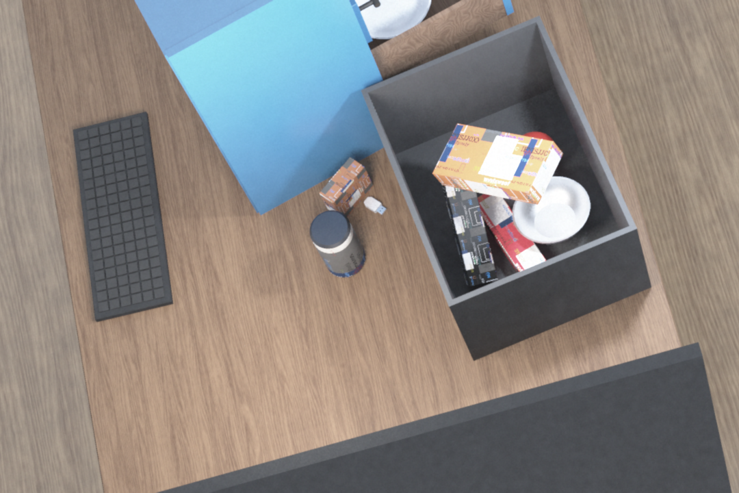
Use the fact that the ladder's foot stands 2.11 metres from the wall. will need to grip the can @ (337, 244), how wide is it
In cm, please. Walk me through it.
Distance from the camera ≈ 367.3 cm
Endpoints: (319, 253), (356, 234)
Size in the image = sqrt((356 - 319)^2 + (253 - 234)^2) = 42 px
Focal length ≈ 2350 px
True size = distance from the camera * size in the image / focal length = 367.3 * 42 / 2350 = 6.6 cm
